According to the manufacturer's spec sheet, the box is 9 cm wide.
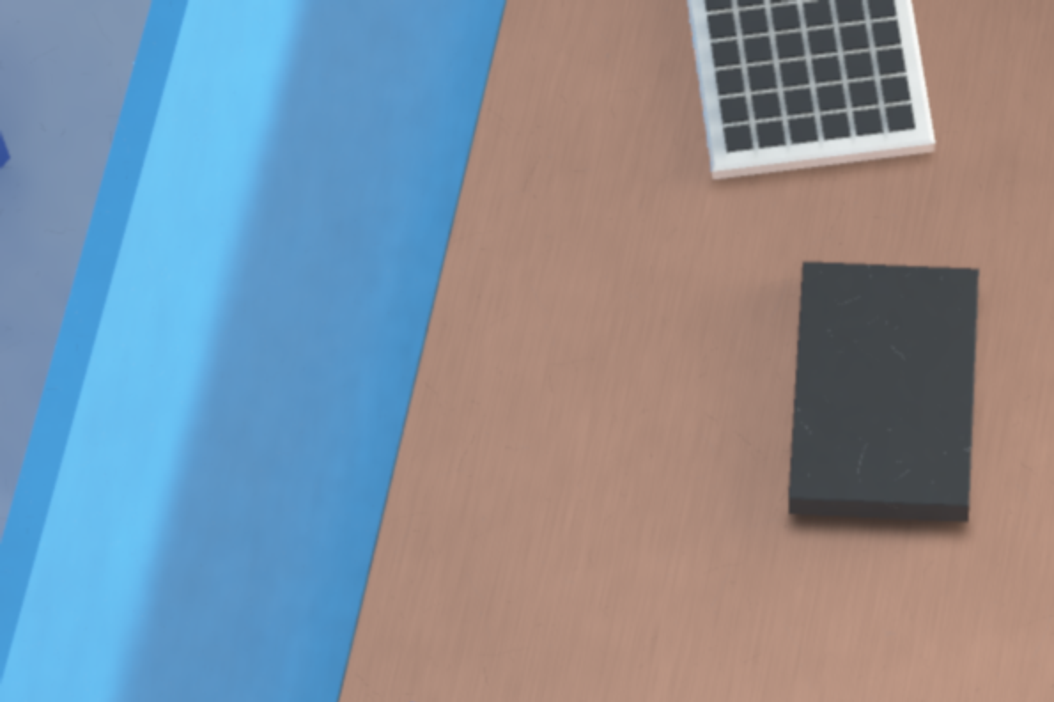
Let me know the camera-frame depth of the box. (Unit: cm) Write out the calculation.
Physical size ≈ 9.0 cm, as given
Opposite edges: (796, 387), (973, 395)
Apparent size = √((973 - 796)² + (395 - 387)²) = 177 px
Focal length ≈ 4330 px
Distance = focal length × physical size / apparent size = 4330 × 9.0 / 177 = 220.2 cm
